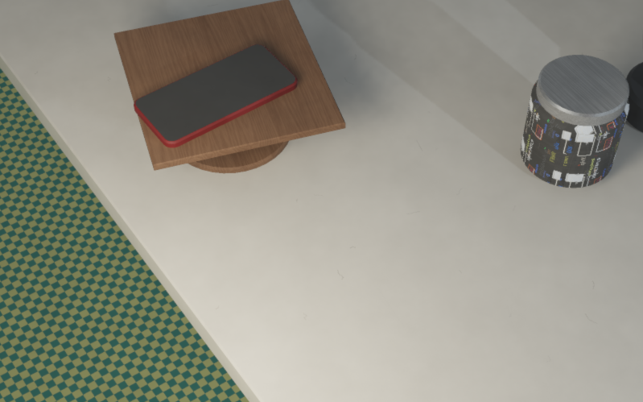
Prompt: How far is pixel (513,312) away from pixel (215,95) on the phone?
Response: 334 mm.

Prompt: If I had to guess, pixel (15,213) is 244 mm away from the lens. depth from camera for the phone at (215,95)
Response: 1051 mm.

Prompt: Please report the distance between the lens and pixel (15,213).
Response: 2137 mm.

